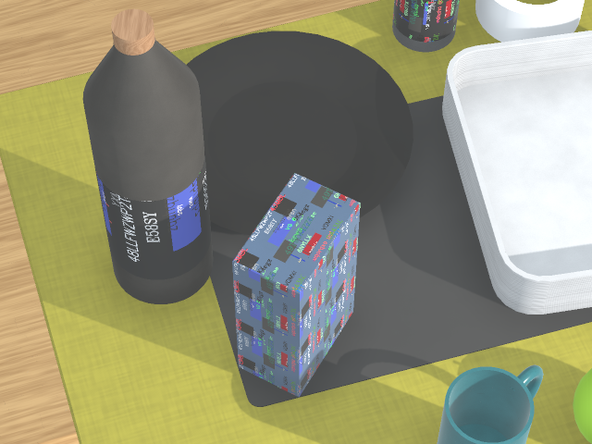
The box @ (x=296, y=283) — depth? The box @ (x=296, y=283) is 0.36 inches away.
It looks closer to 44.1 inches, so I'd double-check that 0.36 inches.
